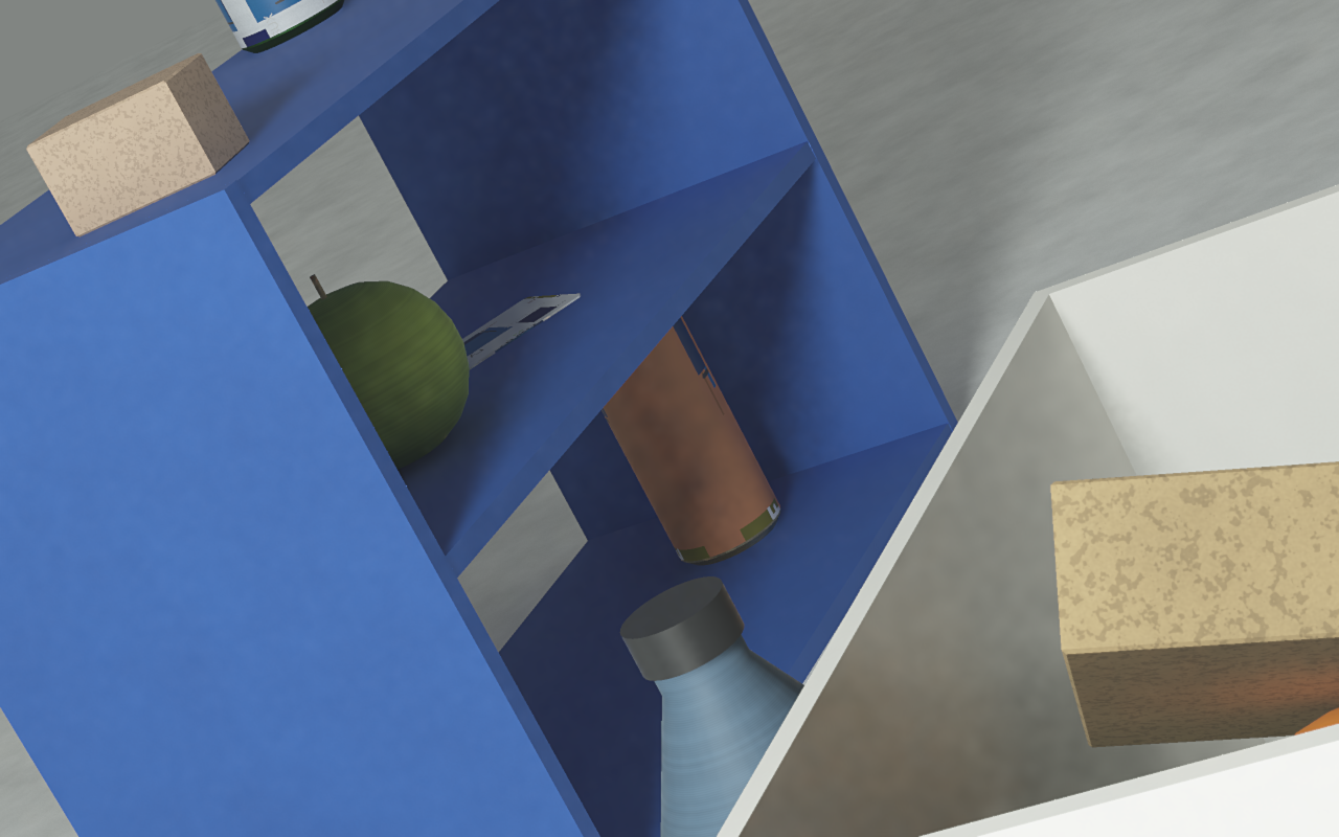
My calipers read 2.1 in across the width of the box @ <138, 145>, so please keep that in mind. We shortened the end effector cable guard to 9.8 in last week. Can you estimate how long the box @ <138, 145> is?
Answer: about 3.7 in
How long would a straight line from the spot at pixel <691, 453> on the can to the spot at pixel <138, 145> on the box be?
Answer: about 20.8 in
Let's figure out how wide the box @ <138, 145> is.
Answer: 2.1 in
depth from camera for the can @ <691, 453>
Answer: about 75.2 in
